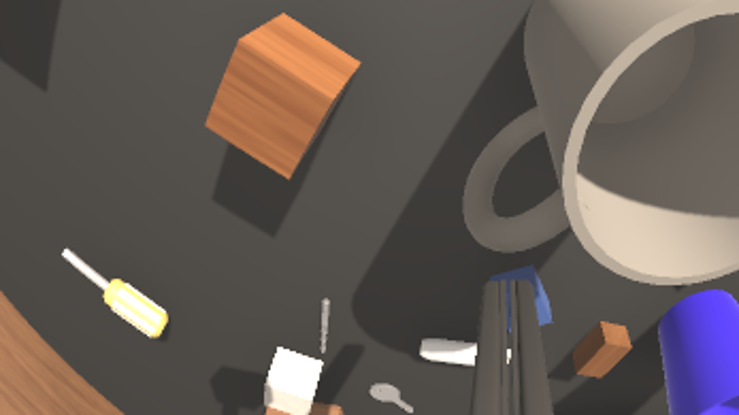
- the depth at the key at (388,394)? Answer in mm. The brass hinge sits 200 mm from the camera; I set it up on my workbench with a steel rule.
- About 332 mm.
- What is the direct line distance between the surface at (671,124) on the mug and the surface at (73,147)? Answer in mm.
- About 334 mm.
